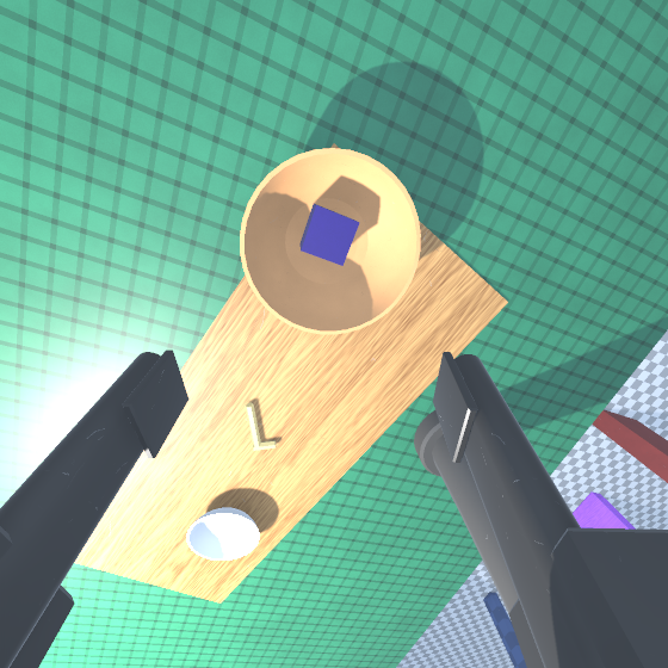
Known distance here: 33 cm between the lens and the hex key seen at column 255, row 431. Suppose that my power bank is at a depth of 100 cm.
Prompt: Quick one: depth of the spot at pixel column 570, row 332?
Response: 33.7 cm.

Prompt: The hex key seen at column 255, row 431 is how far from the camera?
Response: 33 cm.

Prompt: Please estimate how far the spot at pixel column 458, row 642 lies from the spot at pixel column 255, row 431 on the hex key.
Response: 254.1 cm.

